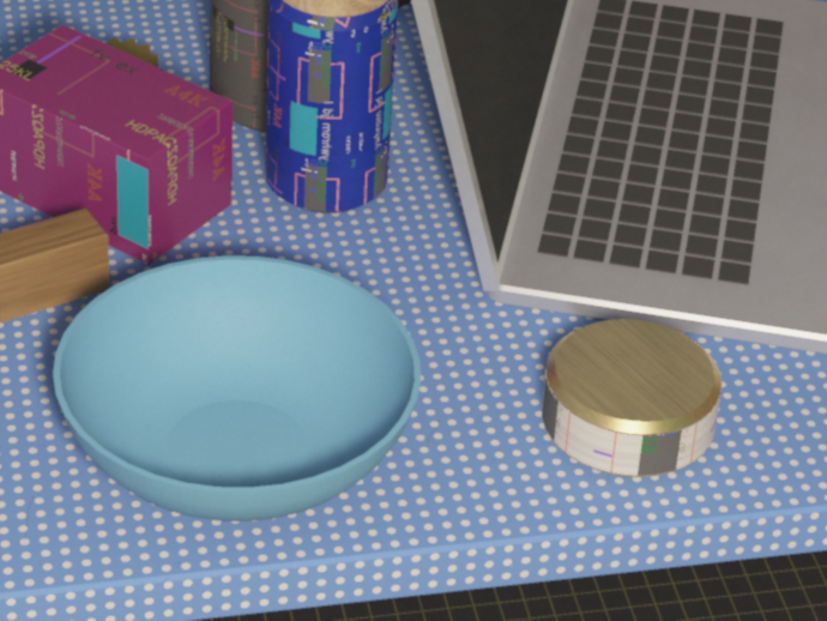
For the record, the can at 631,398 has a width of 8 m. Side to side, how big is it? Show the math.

8 m can't be right, so I'll go by the picture.
Distance from the camera ≈ 122.8 cm
Endpoints: (544, 384), (717, 411)
Size in pixels = sqrt((717 - 544)^2 + (411 - 384)^2) = 175 px
Focal length ≈ 2580 px
Real size = distance from the camera * size in pixels / focal length = 122.8 * 175 / 2580 = 8.3 cm
